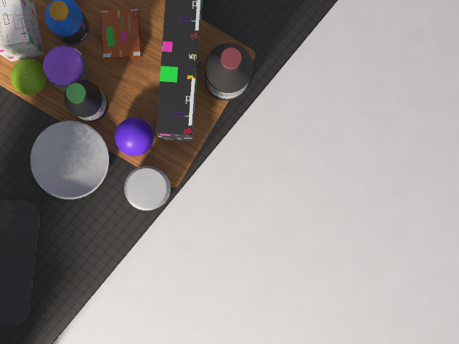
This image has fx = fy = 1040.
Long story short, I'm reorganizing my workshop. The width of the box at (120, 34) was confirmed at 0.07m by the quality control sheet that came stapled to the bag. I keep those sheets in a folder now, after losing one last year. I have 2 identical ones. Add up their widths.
0.14m

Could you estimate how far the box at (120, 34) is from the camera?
1.92m

